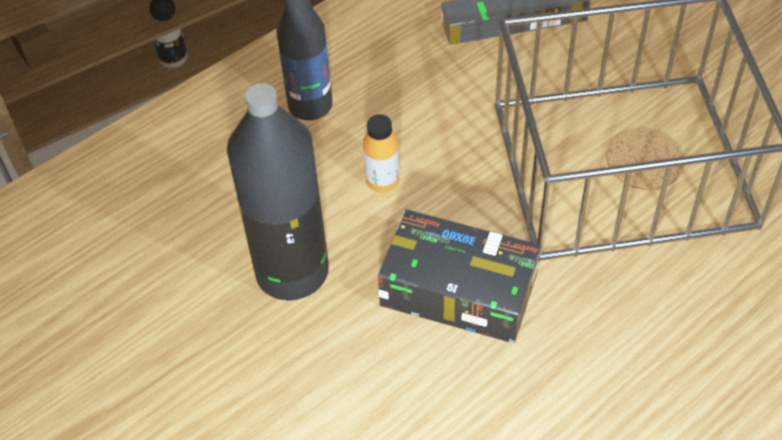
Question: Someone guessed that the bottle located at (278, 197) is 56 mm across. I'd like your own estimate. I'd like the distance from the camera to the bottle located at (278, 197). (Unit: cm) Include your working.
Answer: Actual size ≈ 8.4 cm
Endpoints: (238, 200), (317, 182)
Size in pixels = √((317 − 238)² + (200 − 182)²) = 81 px
Focal length ≈ 1150 px
Distance = focal length × actual size / size in pixels = 1150 × 8.4 / 81 = 119.3 cm
